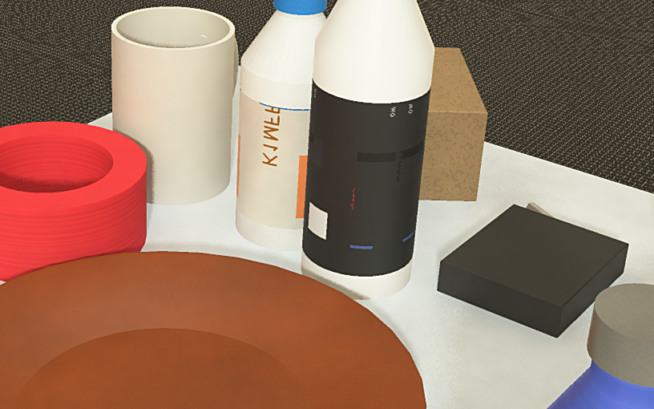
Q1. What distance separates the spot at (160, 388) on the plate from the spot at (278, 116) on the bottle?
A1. approx 17.7 cm

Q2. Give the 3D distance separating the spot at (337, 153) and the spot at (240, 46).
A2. 217.4 cm or so.

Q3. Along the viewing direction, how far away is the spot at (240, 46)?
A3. Maybe 283.8 cm.

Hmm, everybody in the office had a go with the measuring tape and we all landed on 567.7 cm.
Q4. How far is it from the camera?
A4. 567.7 cm from the camera.

